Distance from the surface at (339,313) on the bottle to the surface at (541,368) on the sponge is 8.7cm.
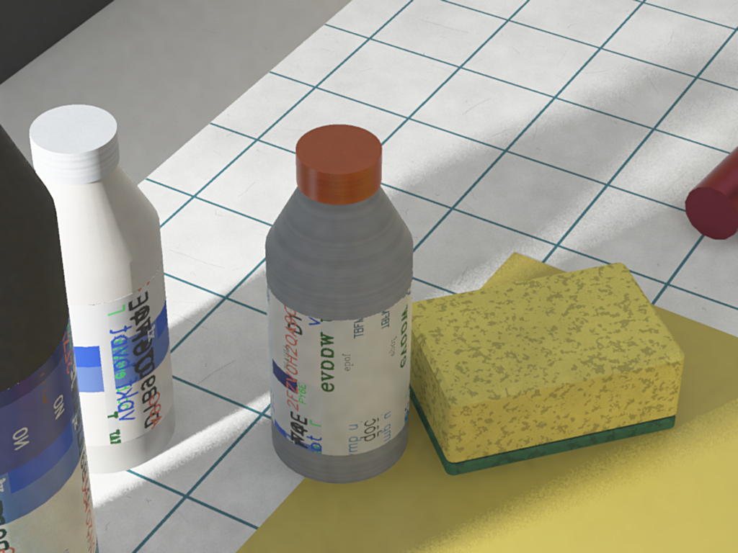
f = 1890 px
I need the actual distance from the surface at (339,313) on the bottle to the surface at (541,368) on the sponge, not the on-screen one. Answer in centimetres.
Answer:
8.7cm
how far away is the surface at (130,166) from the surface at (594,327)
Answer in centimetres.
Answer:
about 164.4cm
